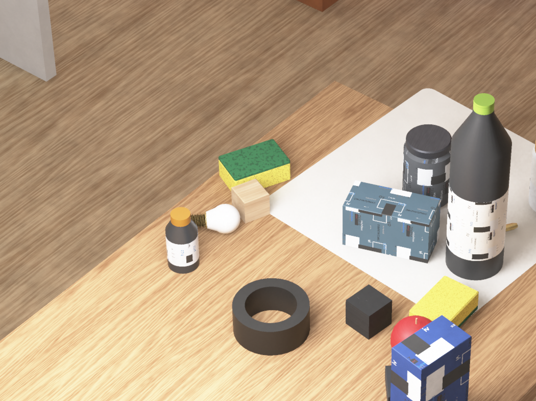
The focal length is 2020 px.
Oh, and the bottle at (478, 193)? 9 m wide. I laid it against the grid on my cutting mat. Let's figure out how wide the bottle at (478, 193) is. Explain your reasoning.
9 m can't be right, so I'll go by the picture.
Depth ≈ 294.8 cm
Endpoints: (449, 185), (508, 188)
Span in pixels = √((508 − 449)² + (188 − 185)²) = 59 px
Actual span = depth × span in pixels / focal length = 294.8 × 59 / 2020 = 8.6 cm
